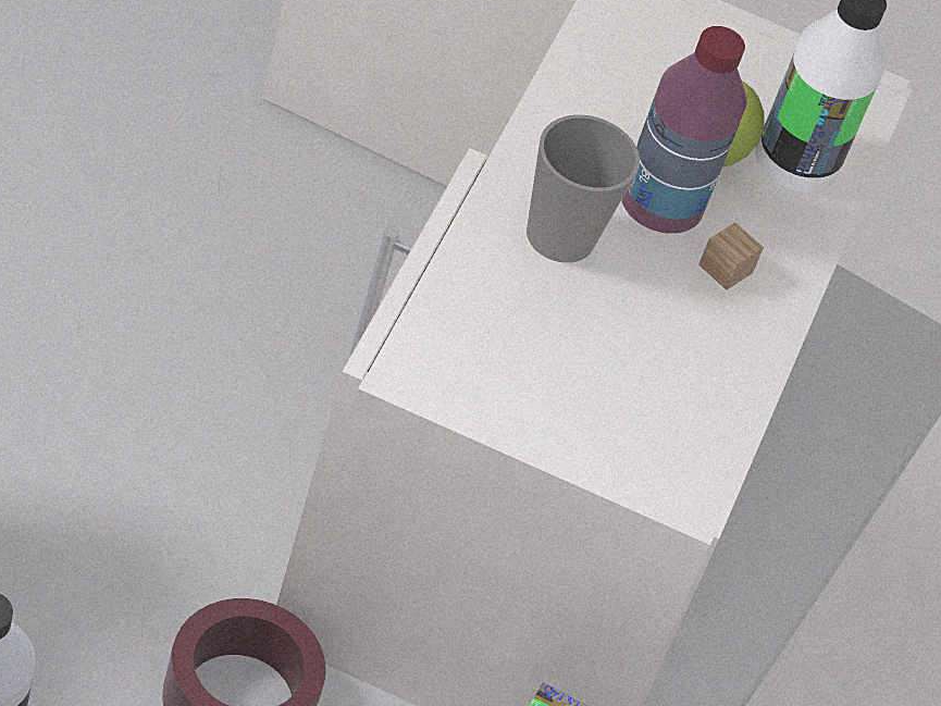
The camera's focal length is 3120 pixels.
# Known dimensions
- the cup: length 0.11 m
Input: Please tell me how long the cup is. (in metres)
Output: 0.11 m
